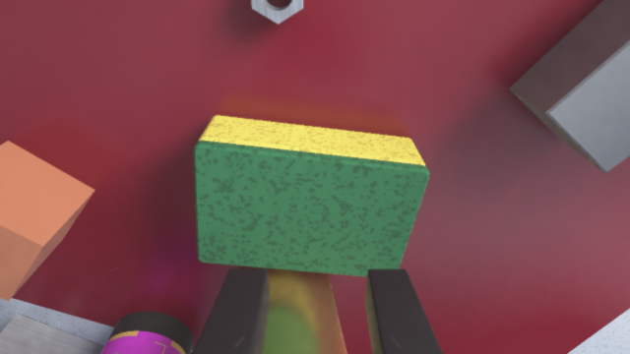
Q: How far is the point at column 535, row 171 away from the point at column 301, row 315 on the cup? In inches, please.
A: Going straight from the point at column 301, row 315 on the cup to the point at column 535, row 171 covers 5 inches.
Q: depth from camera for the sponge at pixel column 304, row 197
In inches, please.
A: The camera is separated from the sponge at pixel column 304, row 197 by 6 inches.
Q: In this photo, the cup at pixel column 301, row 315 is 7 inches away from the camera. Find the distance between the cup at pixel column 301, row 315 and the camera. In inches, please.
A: Relative to the camera, the cup at pixel column 301, row 315 sits at a depth of 7 inches.
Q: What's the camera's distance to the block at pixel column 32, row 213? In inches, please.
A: The distance from the camera to the block at pixel column 32, row 213 is 7 inches.
